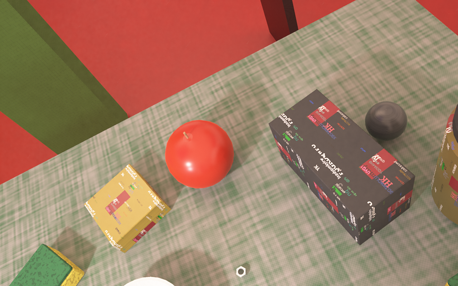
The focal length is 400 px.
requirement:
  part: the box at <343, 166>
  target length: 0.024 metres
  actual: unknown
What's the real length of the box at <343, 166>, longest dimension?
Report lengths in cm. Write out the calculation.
Distance from the camera ≈ 40.4 cm
Edge pixels: (294, 105), (394, 219)
Span in pixels = √((394 - 294)² + (219 - 105)²) = 152 px
Physical span = distance from the camera · span in pixels / focal length = 40.4 · 152 / 400 = 15.4 cm
